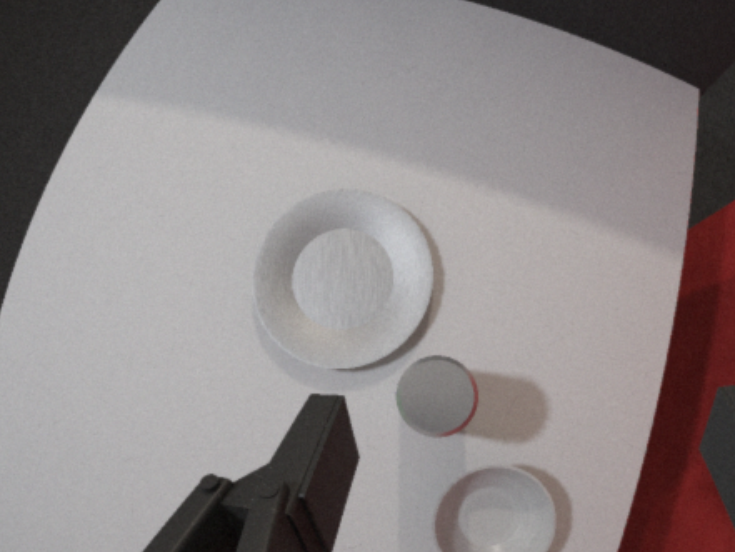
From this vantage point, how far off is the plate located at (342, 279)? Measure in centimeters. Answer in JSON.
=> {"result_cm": 51.3}
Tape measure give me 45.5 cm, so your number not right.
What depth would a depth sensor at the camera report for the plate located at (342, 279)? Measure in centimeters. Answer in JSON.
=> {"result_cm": 45.5}
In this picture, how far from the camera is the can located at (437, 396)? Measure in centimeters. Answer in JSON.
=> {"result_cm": 31.9}
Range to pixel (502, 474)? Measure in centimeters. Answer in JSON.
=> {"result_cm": 38.2}
